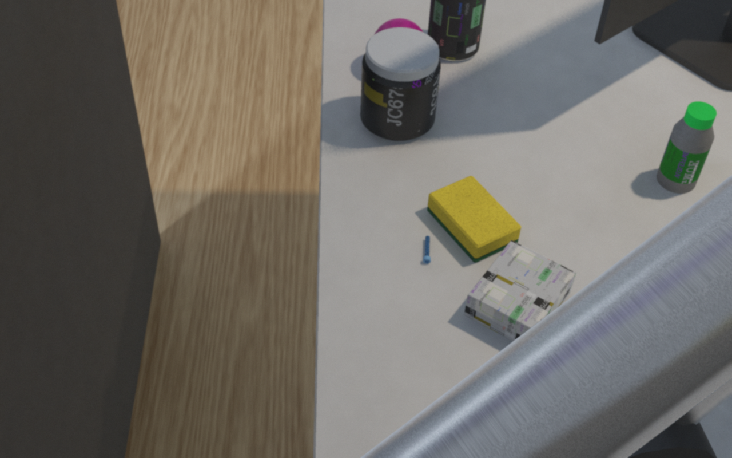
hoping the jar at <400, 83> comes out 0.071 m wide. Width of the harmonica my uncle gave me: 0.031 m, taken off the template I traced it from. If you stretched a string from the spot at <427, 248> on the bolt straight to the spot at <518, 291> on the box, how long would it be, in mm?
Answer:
114 mm
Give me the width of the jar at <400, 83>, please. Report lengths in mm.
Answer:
84 mm
